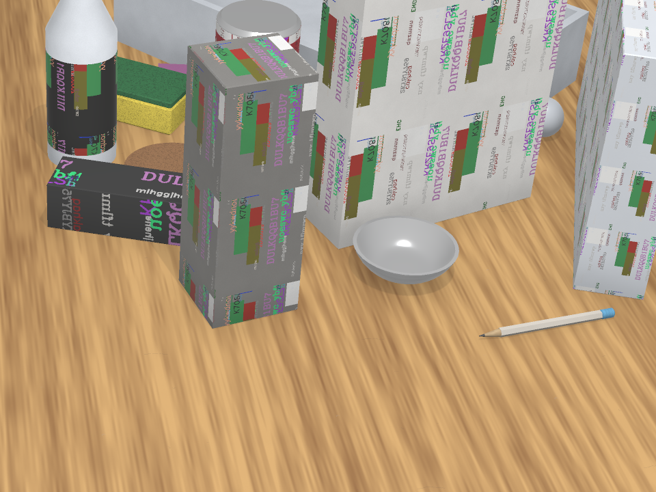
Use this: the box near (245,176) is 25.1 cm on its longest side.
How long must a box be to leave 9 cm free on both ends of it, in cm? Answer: 43.1 cm
